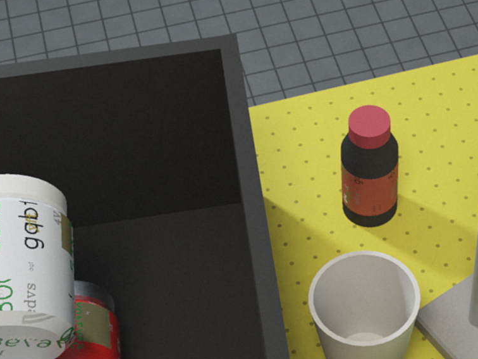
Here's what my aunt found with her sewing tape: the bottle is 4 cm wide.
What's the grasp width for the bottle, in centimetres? 4
